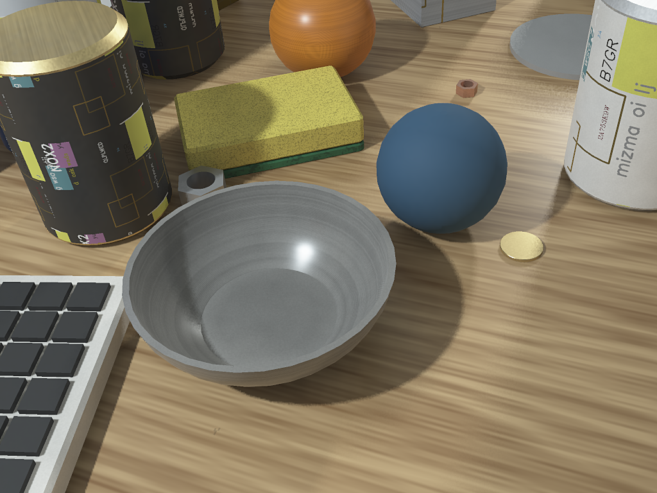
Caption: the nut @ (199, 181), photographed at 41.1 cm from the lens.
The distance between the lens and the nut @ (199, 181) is 41.1 cm.
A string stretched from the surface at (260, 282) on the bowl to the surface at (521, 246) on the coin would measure 13.5 cm.
